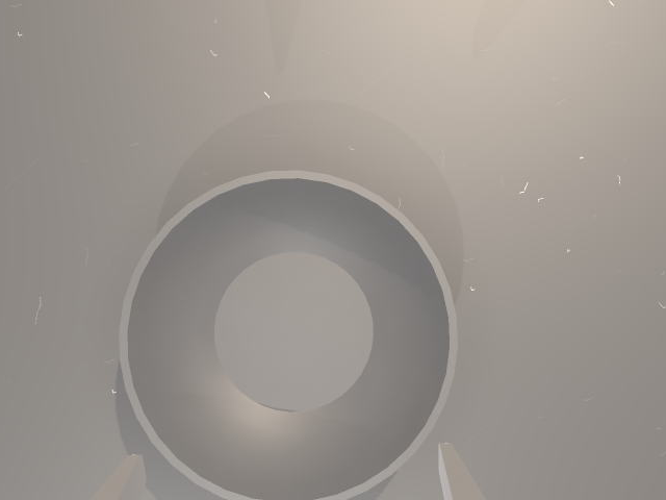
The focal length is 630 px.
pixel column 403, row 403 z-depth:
9.7 in
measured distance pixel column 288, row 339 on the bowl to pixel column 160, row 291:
2.2 in
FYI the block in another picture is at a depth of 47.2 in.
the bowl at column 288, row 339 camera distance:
10.3 in
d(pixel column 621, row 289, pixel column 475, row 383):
3 in
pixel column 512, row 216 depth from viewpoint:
10.6 in
